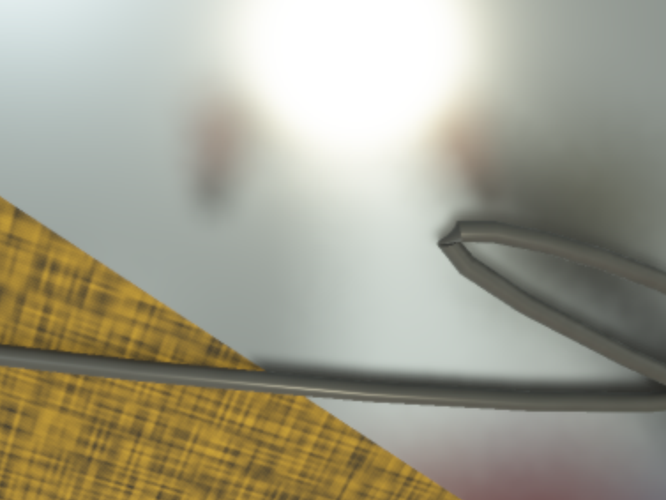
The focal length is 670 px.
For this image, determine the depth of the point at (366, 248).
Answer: 0.168 m
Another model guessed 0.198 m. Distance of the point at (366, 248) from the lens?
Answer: 0.168 m
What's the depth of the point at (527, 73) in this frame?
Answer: 0.151 m
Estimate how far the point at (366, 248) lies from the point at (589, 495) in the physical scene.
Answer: 0.105 m
